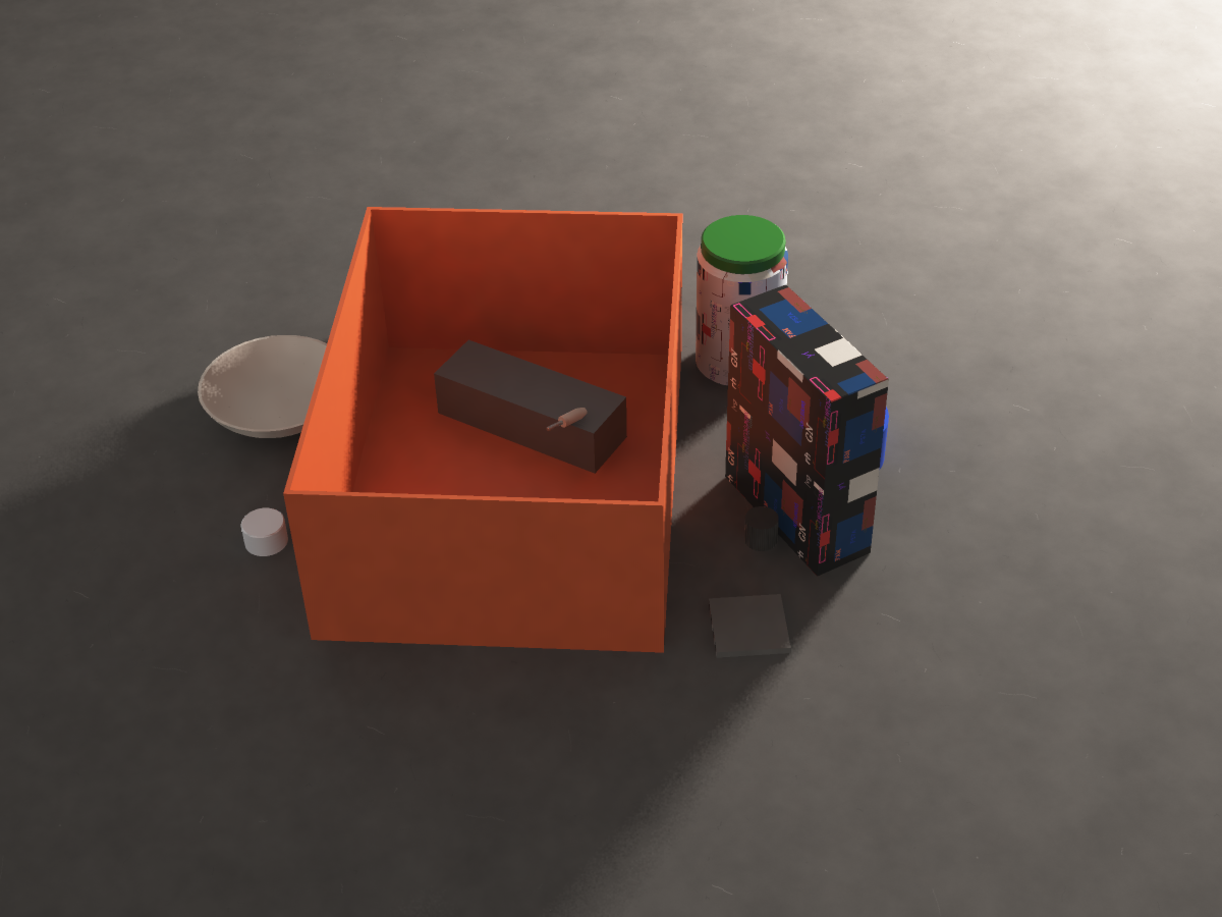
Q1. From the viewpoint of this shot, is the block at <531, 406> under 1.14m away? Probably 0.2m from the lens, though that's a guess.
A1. No

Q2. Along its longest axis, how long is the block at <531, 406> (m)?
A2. 0.19

